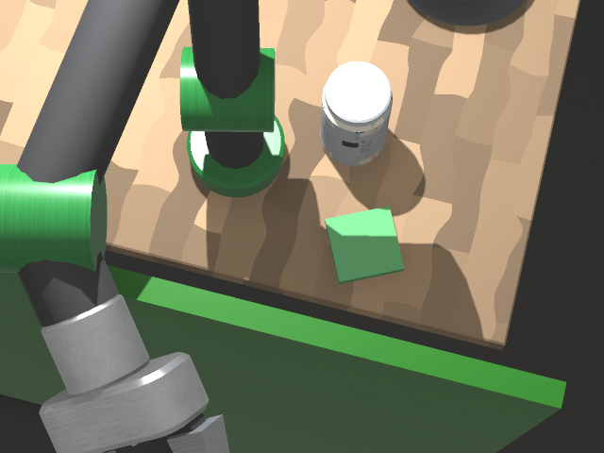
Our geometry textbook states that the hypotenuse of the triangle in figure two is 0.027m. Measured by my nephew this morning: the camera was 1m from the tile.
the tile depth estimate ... 1m
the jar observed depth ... 0.9m
